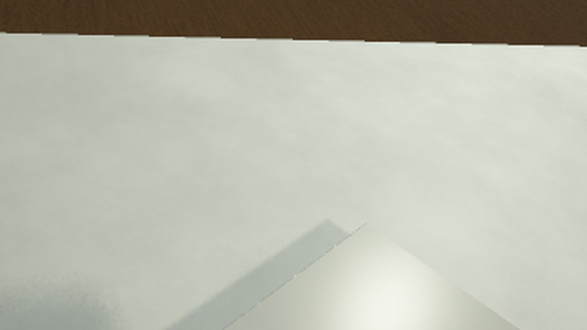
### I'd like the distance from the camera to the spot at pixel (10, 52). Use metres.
roughly 0.34 meters

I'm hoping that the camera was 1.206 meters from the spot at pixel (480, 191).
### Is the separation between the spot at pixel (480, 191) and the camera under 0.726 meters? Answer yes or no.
yes

